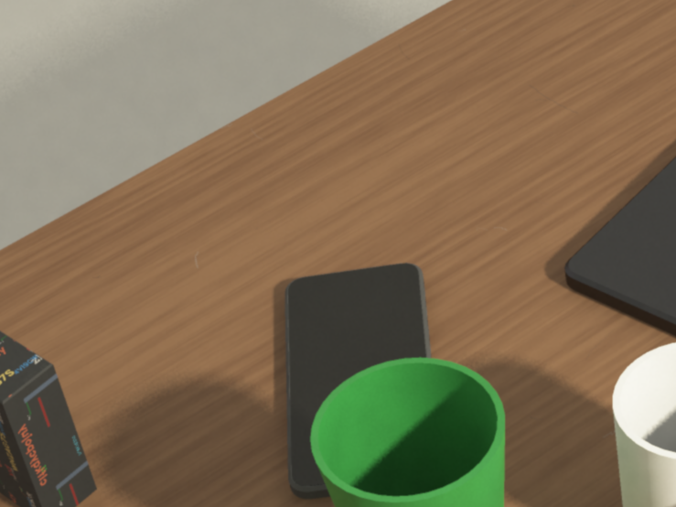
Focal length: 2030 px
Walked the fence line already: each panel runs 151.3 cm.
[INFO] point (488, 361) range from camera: 96.5 cm.
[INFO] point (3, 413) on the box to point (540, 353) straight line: 25.5 cm.
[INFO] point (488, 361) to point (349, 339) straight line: 6.8 cm.
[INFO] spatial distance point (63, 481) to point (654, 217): 31.7 cm.
